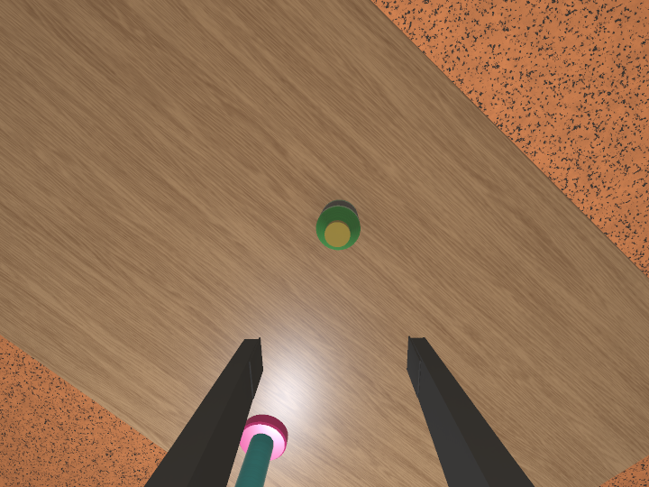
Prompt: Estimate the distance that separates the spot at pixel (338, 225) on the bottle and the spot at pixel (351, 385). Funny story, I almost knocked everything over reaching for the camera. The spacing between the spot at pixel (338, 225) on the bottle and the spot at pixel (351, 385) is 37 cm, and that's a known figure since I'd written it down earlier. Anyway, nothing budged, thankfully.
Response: 37 cm.

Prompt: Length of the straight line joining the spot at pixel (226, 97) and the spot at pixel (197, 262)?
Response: Approximately 28.7 cm.

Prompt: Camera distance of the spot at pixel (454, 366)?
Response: Approximately 57.2 cm.

